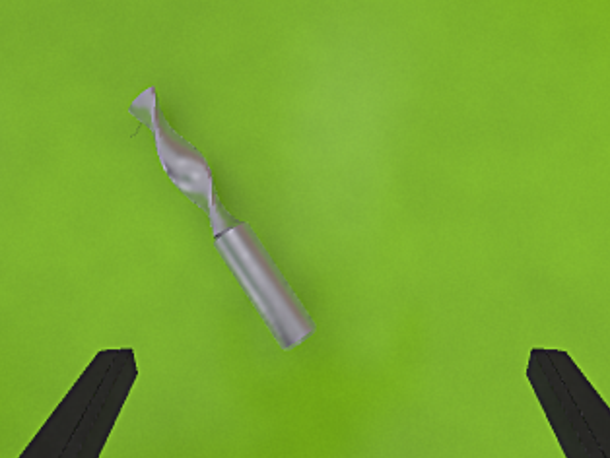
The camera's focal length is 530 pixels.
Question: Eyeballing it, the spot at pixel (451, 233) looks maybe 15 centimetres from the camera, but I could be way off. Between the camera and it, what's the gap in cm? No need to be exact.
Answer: around 17 centimetres

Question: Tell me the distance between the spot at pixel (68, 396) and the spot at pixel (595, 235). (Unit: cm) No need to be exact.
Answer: around 16 centimetres

